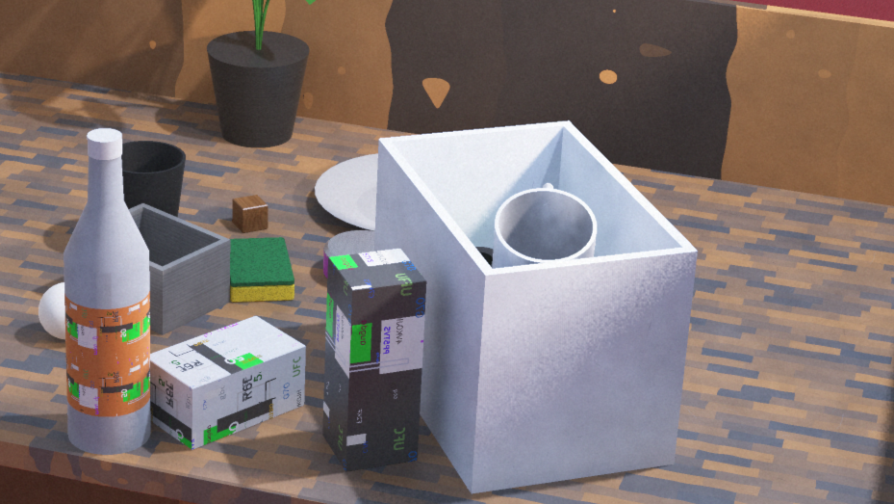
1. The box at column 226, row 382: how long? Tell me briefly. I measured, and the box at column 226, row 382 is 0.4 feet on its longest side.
0.4 feet.
